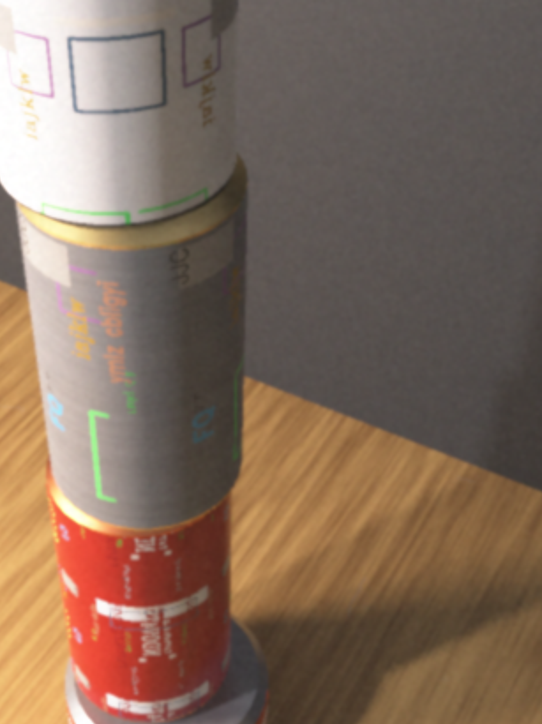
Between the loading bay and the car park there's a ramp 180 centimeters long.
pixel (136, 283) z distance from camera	32.3 centimeters.
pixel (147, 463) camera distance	36.9 centimeters.
